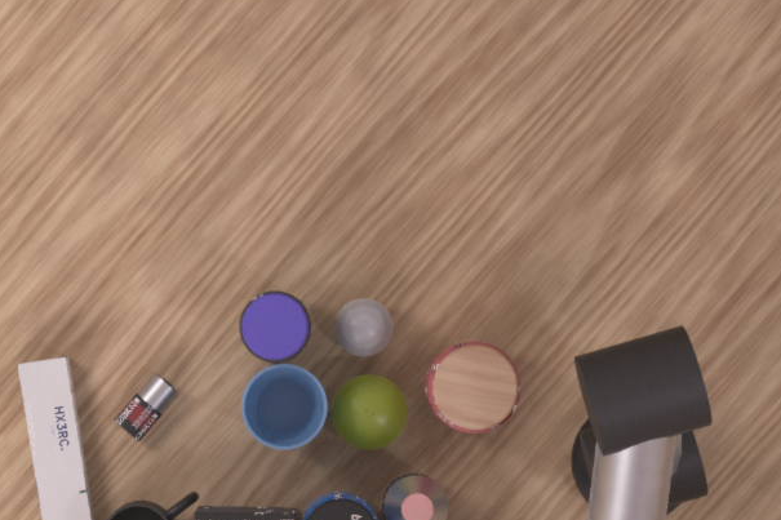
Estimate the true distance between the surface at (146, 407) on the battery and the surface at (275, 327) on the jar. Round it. 0.2 m.
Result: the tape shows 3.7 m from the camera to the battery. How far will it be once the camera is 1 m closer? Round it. 2.7 m.
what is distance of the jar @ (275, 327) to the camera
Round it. 3.6 m.
